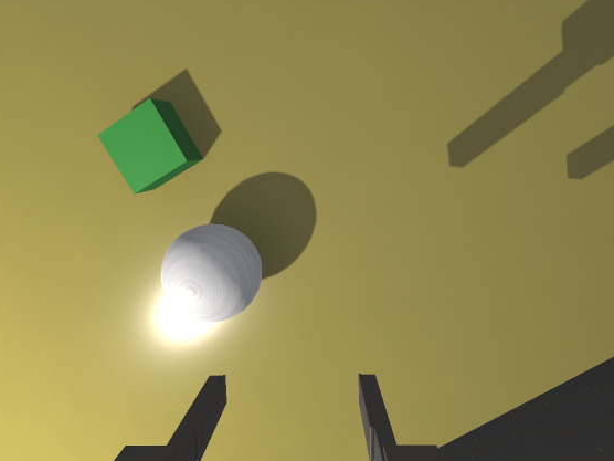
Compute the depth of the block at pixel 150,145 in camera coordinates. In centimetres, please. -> 24.3 cm.
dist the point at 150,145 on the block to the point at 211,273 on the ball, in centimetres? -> Just about 9.9 cm.
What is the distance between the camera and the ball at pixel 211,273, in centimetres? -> That's 21.6 cm.
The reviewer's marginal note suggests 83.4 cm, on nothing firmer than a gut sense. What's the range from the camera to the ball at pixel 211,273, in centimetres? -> That's 21.6 cm.
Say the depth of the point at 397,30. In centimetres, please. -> About 22.3 cm.
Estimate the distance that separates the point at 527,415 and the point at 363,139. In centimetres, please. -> 59.4 cm or so.
